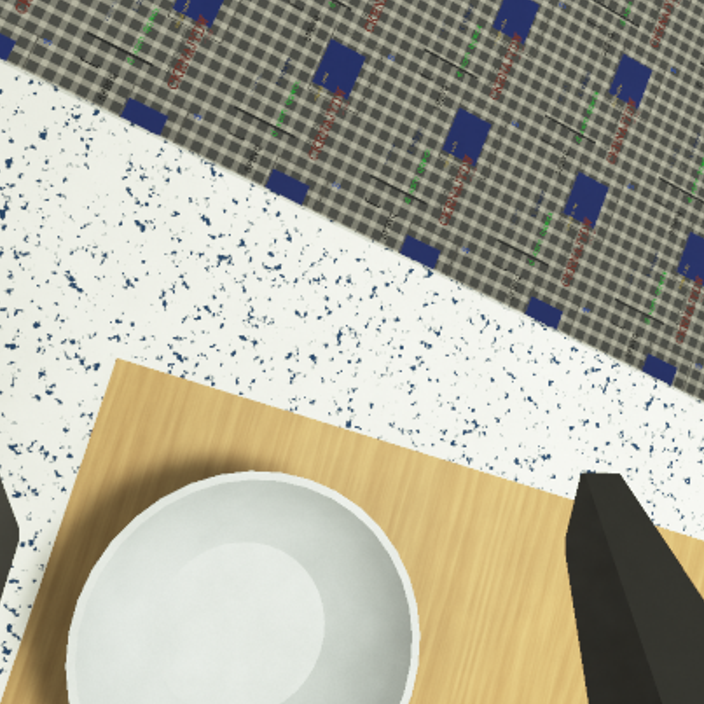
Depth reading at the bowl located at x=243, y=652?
Somewhere near 334 millimetres.
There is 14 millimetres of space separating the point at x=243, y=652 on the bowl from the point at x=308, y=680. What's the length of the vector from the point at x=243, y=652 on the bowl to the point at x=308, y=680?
You said it's 14 millimetres.
